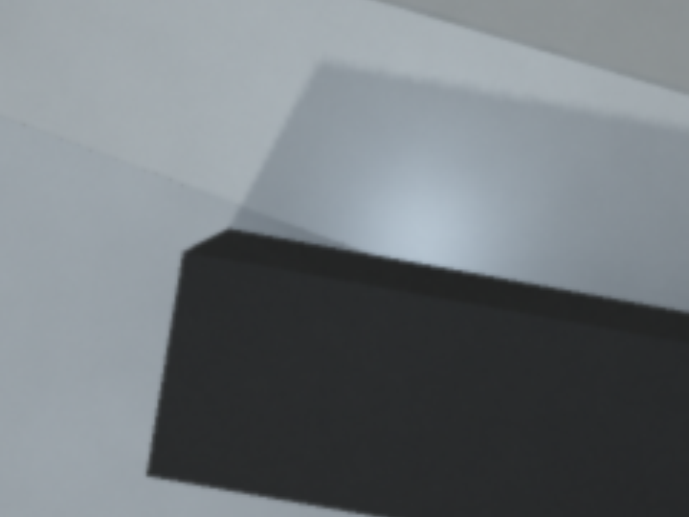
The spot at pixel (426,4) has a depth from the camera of 0.924 m.
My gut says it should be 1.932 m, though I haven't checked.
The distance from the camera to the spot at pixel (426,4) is 0.924 m.
